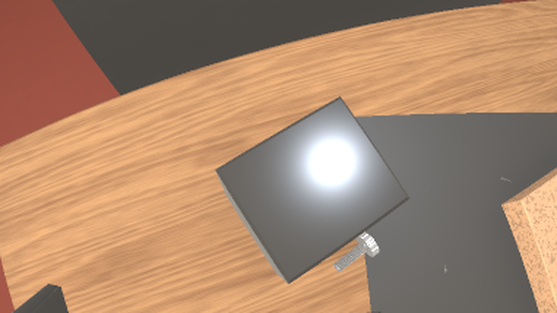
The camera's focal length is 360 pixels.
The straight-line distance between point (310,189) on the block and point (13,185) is 18 centimeters.
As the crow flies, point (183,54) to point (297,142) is 61 centimeters.
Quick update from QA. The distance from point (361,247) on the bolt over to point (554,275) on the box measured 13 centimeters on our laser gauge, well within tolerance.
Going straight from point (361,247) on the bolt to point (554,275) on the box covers 13 centimeters.
